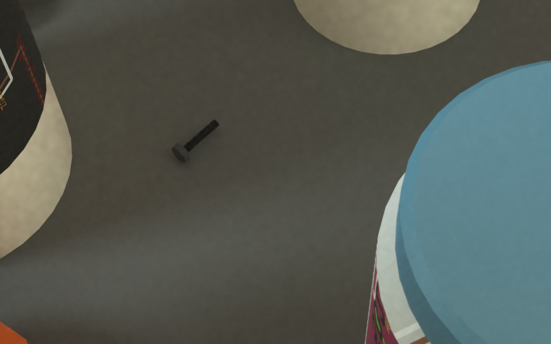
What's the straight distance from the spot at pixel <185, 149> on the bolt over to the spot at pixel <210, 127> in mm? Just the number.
14

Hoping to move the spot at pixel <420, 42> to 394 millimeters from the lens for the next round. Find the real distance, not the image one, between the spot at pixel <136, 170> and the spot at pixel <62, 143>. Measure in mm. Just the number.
28

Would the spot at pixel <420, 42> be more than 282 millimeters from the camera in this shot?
Yes

